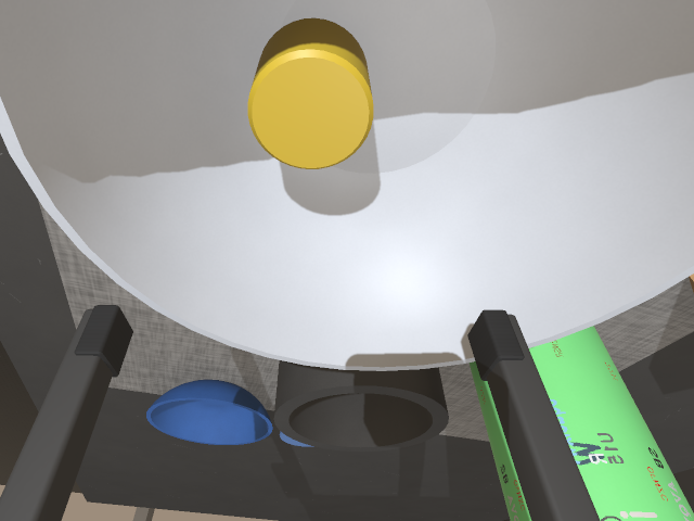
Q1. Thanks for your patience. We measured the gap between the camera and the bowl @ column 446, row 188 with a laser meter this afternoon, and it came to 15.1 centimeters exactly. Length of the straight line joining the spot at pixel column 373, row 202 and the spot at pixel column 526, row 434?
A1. Roughly 9.2 centimeters.

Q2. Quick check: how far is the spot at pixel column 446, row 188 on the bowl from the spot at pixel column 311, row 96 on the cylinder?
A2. Roughly 7 centimeters.

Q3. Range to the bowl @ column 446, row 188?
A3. 15.1 centimeters.

